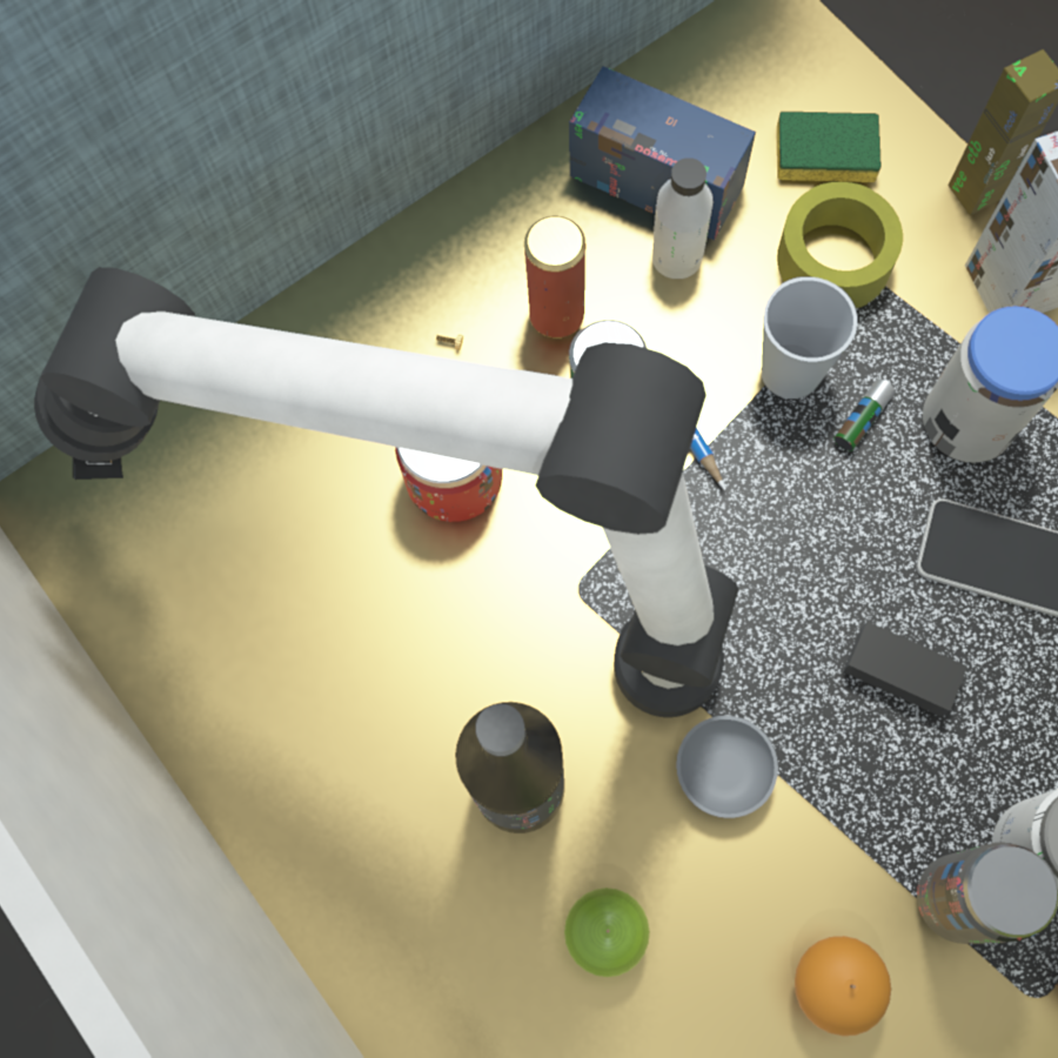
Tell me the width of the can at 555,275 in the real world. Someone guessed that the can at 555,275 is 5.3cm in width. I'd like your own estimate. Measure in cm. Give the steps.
Depth ≈ 112.9 cm
Opposite edges: (527, 277), (584, 277)
Size in the image = 584 - 527 = 57 px
Focal length ≈ 1310 px
True size = depth · size in the image / focal length = 112.9 · 57 / 1310 = 4.9 cm
